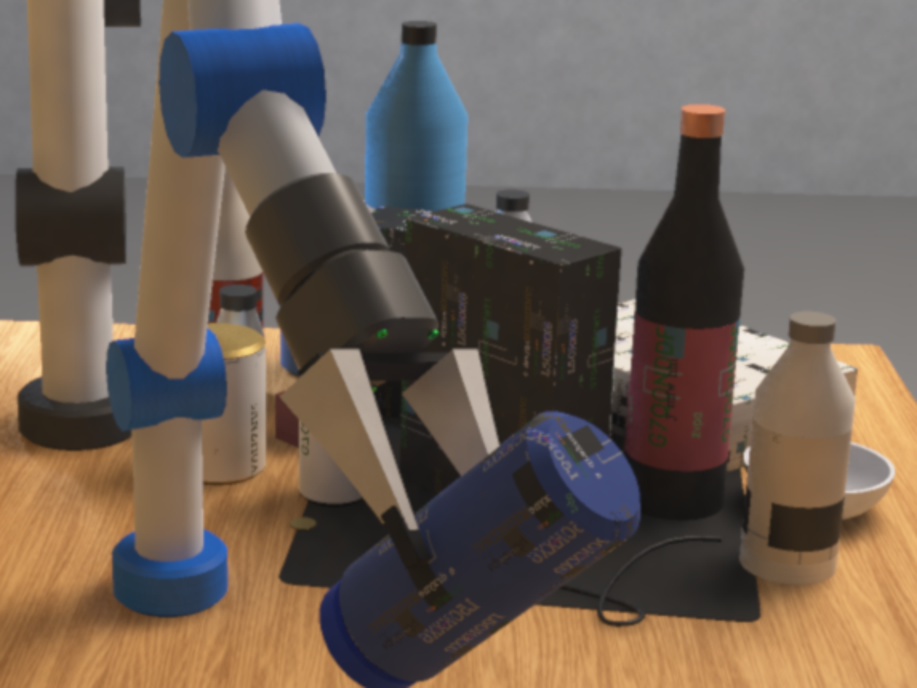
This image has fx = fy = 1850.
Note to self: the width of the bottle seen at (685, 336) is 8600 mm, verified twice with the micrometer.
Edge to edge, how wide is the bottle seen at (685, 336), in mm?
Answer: 8600 mm can't be right. It looks like about 74 mm.
